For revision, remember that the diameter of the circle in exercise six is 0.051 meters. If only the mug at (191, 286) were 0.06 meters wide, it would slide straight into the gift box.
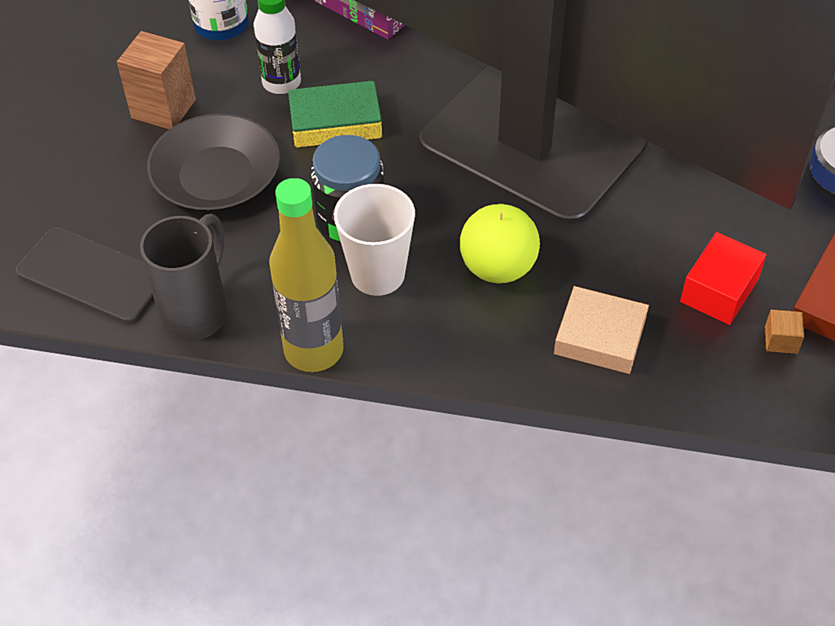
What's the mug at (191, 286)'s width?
approx. 0.07 meters

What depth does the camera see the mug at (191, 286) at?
approx. 1.23 meters

